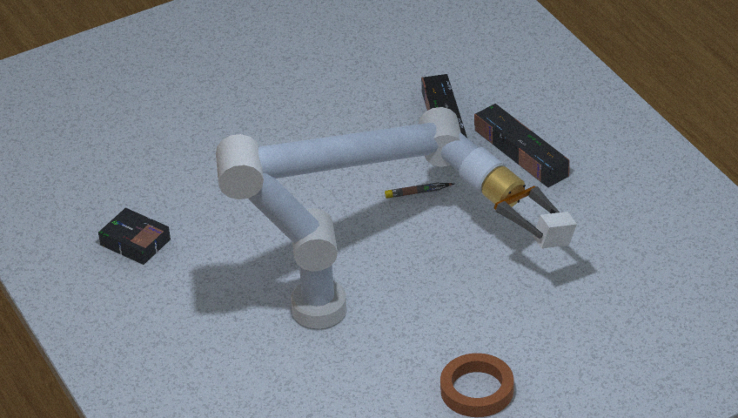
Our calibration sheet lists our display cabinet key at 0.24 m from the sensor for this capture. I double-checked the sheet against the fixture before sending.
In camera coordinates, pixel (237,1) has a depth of 3.88 m.
